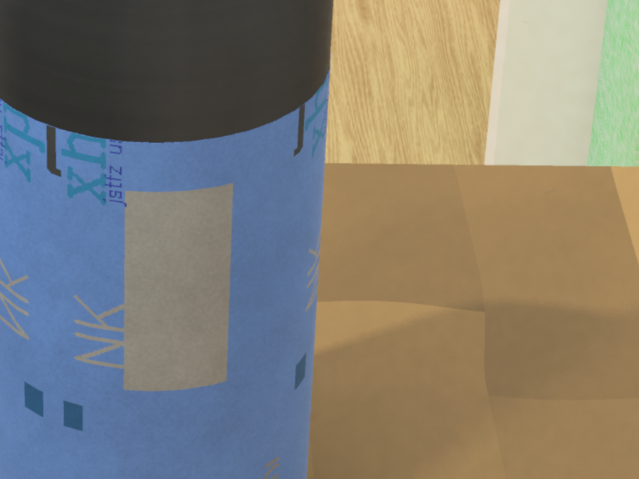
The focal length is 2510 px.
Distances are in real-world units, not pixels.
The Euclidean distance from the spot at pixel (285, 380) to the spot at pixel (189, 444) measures 0.024 m.
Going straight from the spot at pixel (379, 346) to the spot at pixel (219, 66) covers 0.17 m.
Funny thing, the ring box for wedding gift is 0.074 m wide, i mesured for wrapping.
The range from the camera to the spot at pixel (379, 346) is 0.608 m.
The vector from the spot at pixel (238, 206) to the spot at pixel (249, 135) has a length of 0.015 m.
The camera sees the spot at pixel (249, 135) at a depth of 0.462 m.
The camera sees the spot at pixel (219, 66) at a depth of 0.451 m.
